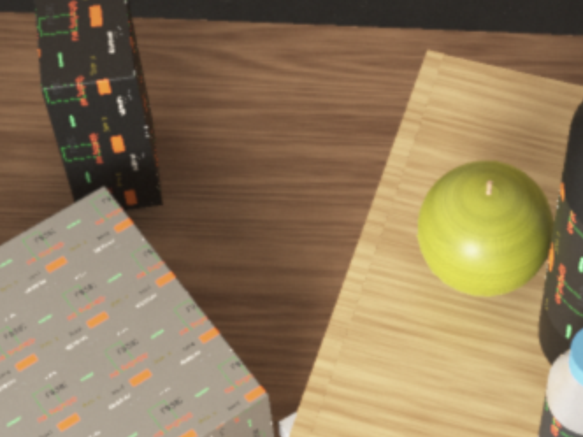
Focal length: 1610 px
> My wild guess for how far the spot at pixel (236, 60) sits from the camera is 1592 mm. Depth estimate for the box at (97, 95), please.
1186 mm
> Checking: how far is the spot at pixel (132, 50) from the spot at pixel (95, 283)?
174 mm
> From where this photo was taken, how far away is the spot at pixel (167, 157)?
1340 mm
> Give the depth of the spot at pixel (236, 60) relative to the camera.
1393 mm
